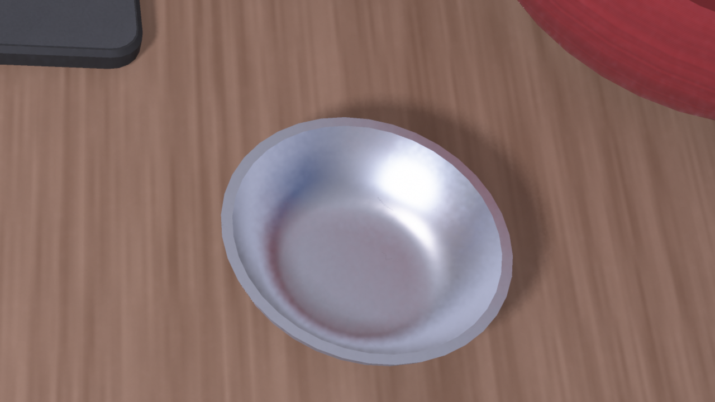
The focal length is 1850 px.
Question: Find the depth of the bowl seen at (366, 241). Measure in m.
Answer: 0.509 m

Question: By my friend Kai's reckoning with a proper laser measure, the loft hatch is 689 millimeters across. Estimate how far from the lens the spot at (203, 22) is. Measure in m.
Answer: 0.548 m

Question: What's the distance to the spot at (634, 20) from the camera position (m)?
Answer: 0.491 m

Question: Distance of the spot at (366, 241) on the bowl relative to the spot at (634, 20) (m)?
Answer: 0.094 m

